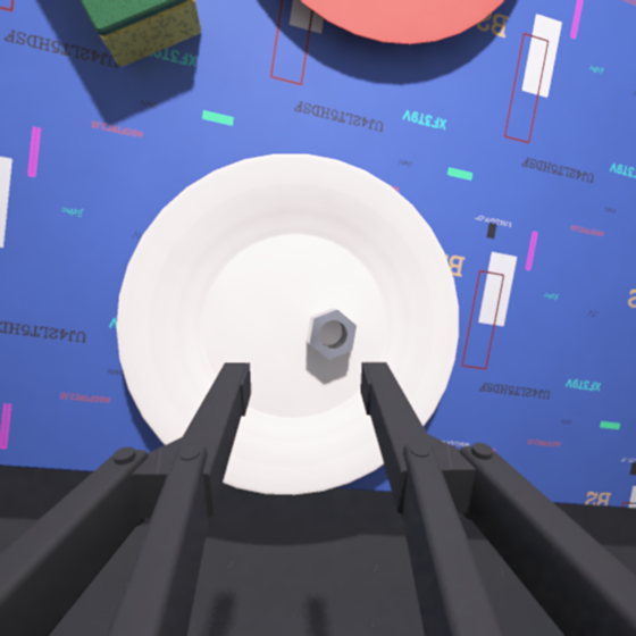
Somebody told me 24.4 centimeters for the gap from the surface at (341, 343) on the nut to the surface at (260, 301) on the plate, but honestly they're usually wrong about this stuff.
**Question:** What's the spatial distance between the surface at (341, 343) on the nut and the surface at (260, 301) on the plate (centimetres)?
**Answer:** about 6.6 centimeters

